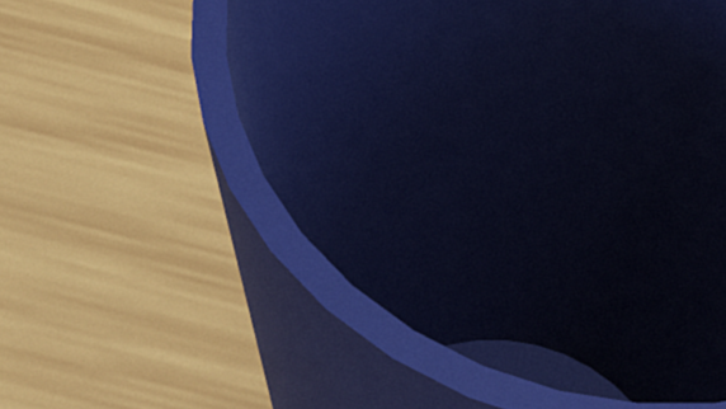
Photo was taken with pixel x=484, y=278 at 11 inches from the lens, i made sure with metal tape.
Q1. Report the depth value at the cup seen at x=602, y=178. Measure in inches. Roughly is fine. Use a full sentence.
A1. Relative to the camera, the cup seen at x=602, y=178 sits at a depth of 10 inches.

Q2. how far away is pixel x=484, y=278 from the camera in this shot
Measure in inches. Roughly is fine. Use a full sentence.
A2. Along the camera's viewing axis, pixel x=484, y=278 is 11 inches out.

